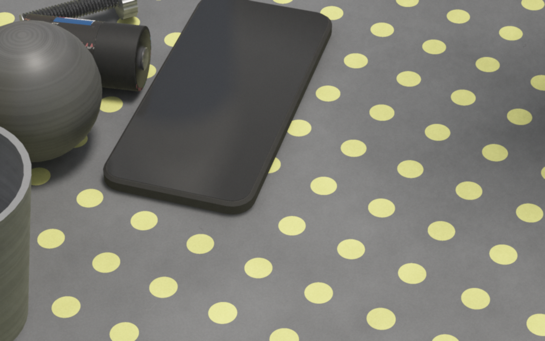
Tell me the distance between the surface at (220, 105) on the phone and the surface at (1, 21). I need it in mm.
roughly 145 mm
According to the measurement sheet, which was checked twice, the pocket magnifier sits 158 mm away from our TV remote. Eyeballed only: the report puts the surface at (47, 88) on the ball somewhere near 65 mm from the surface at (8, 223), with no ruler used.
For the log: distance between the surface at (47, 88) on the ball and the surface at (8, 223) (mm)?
Roughly 110 mm.
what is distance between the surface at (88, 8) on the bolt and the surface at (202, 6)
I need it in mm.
The distance is about 61 mm.
